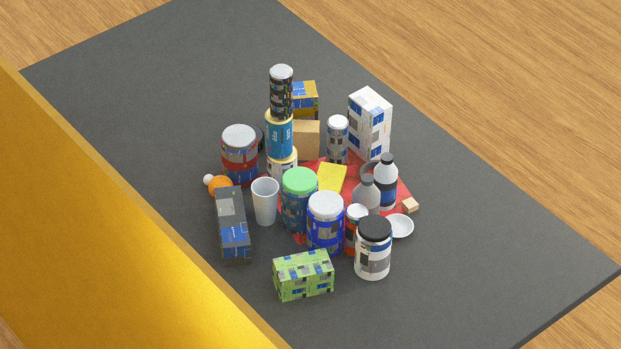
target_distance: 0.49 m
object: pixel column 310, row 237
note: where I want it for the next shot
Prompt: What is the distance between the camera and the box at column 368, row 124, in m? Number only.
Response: 2.99

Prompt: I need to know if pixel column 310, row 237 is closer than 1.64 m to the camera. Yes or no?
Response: no

